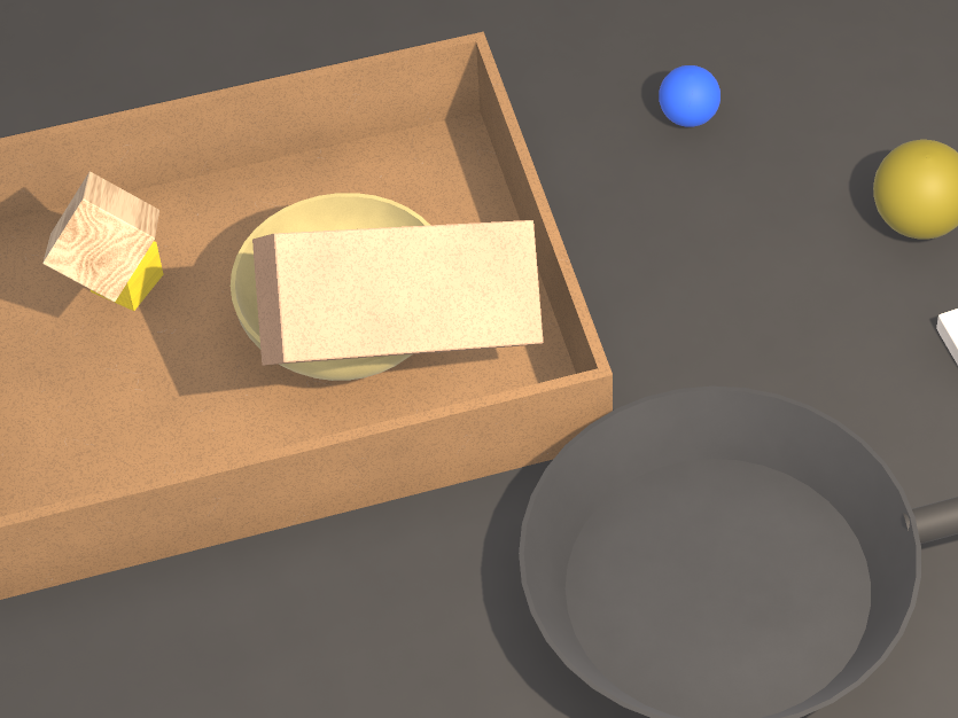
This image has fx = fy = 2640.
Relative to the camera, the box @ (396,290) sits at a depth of 1.61 meters.
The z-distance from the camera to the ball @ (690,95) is 1.81 meters.
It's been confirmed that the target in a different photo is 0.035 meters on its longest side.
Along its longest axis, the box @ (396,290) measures 0.18 meters.
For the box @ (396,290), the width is 0.08 meters.
